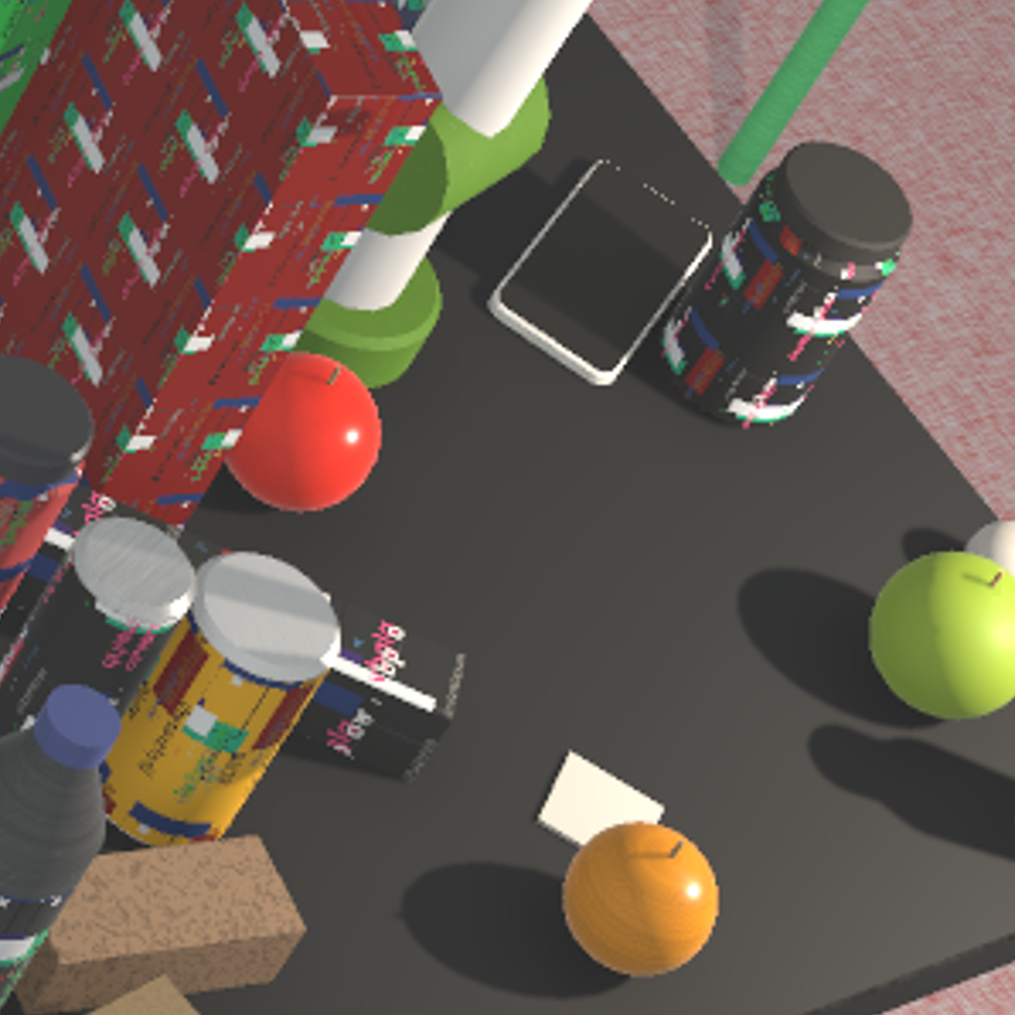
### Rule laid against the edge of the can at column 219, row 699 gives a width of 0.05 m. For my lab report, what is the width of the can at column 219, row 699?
0.05 m

